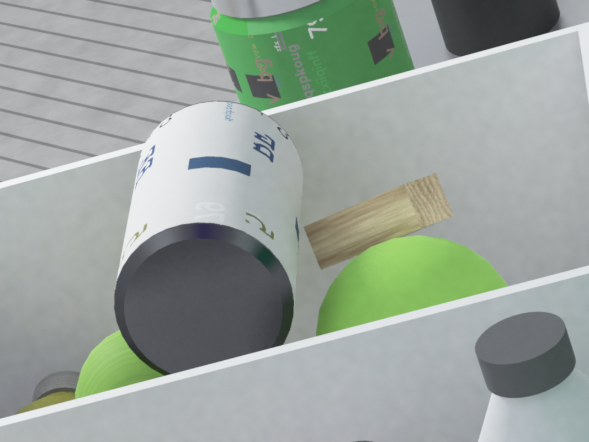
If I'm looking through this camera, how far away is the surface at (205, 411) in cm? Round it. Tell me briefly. Maybe 110 centimeters.
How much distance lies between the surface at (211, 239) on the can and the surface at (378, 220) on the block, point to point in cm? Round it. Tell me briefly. Just about 9 centimeters.
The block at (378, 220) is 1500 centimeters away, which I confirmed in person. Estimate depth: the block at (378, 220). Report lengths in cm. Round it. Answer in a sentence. It looks closer to 117 centimeters, so I'd double-check that 1500 centimeters.
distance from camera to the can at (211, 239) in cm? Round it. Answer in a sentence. It's roughly 112 centimeters from the lens.
